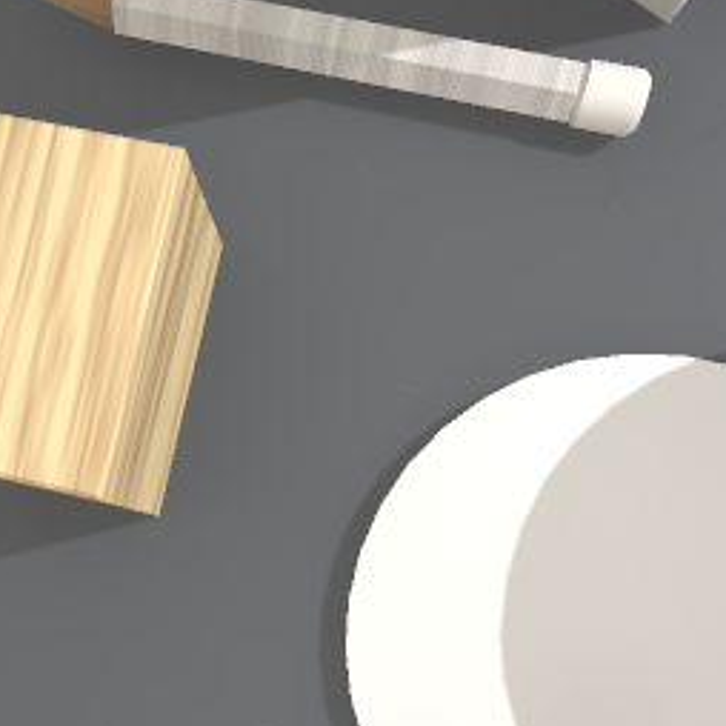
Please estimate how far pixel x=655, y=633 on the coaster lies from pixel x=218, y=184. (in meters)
0.103
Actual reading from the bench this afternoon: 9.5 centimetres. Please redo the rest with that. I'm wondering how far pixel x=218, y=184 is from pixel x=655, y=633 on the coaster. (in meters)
0.095
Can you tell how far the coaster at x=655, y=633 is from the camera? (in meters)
0.142
